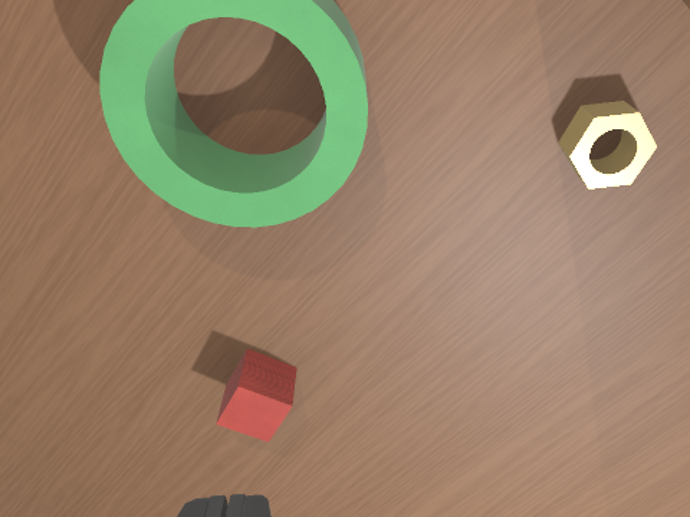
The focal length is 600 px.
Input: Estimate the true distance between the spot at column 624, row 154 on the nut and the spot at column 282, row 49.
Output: Around 18.3 centimetres.
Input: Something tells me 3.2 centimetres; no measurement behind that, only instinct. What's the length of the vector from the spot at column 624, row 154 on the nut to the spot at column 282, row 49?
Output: Around 18.3 centimetres.
